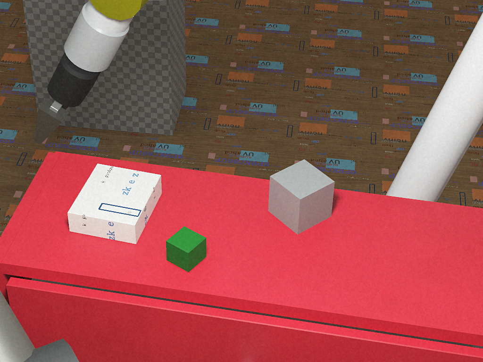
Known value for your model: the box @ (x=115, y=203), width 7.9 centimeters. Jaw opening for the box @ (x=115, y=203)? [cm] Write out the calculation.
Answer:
Real size ≈ 7.9 cm (given)
Answer: 7.9 cm
